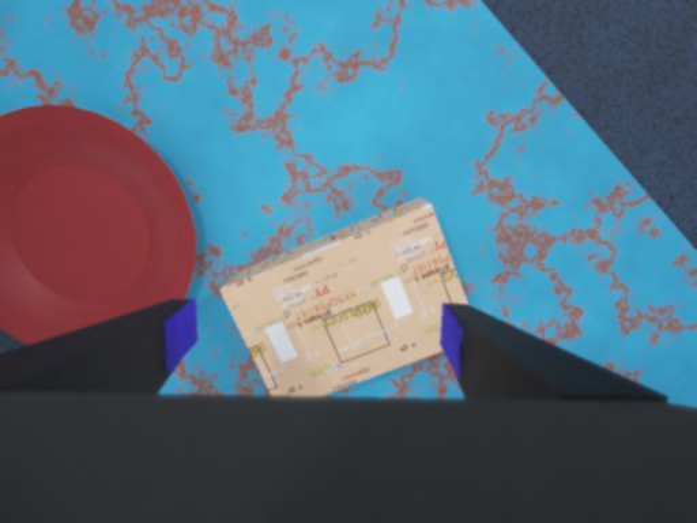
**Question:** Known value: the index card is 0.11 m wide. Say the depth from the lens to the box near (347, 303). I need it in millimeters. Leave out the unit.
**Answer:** 272

